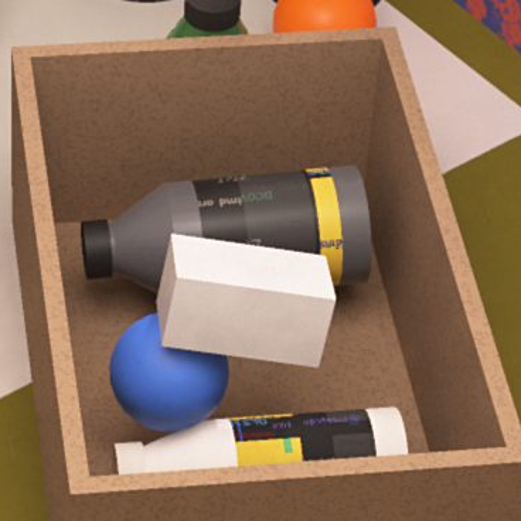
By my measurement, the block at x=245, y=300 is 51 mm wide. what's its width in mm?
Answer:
51 mm
